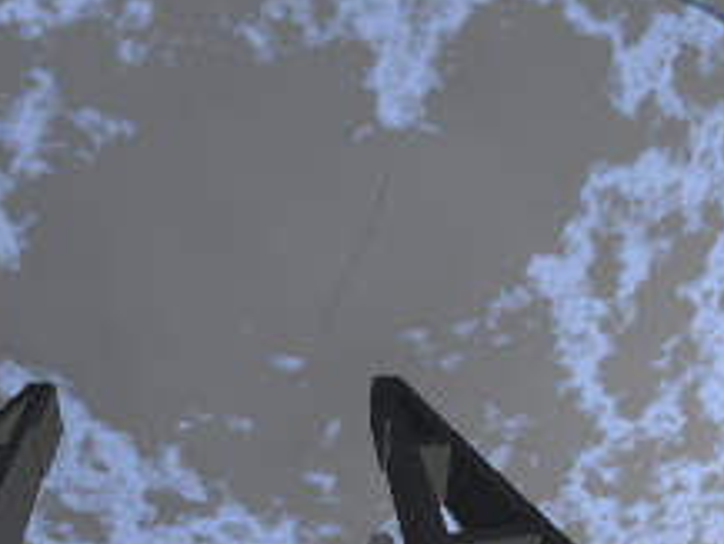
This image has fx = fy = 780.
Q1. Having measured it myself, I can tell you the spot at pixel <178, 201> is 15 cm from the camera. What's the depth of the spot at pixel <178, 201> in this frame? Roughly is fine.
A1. 15 cm

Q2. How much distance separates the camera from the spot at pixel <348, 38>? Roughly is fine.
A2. About 14 cm

